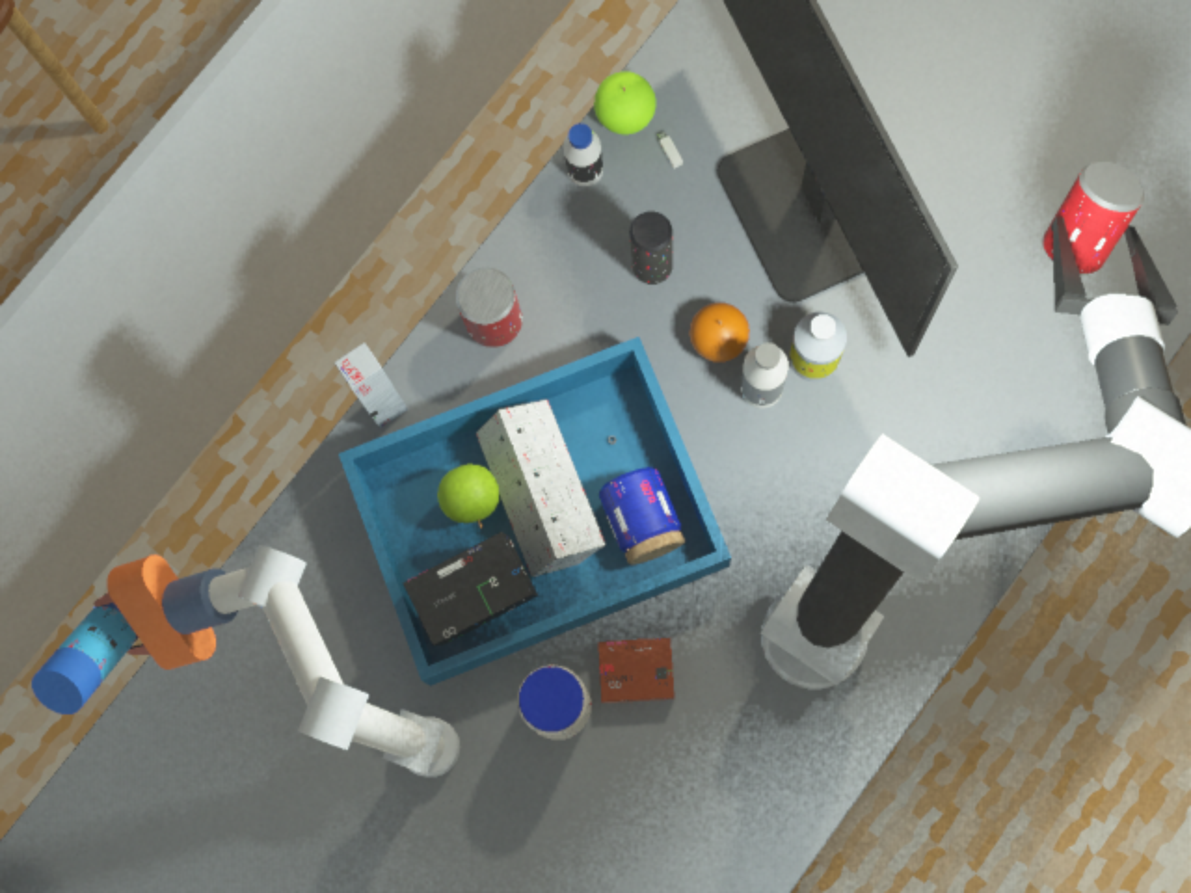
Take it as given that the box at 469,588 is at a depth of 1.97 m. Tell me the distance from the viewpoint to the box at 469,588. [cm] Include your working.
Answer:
Depth = 197.0 cm (given)
So the depth is 197.0 cm.
